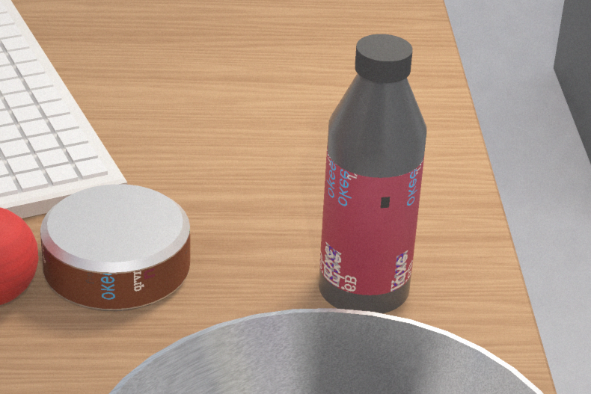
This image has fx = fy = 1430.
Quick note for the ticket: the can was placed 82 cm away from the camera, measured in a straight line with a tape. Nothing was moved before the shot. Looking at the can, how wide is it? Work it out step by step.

Depth: about 82.0 cm (as stated)
Endpoints: (41, 247), (189, 247)
Span in the image = 189 - 41 = 148 px
Physical span = depth * span in the image / focal length = 82.0 * 148 / 1430 = 8.5 cm
